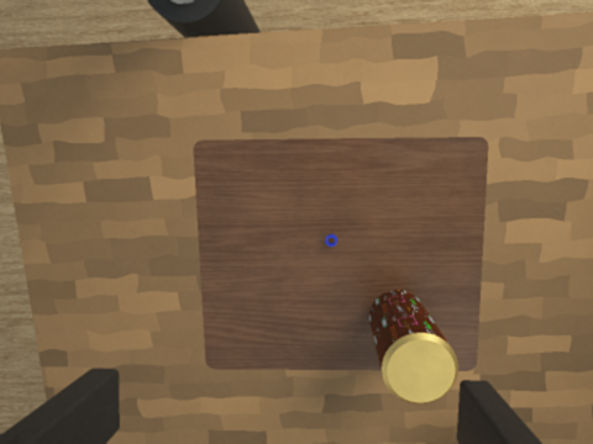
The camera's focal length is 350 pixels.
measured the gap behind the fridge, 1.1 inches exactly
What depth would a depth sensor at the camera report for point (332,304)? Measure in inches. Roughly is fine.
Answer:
16
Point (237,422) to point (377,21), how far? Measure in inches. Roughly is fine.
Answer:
50
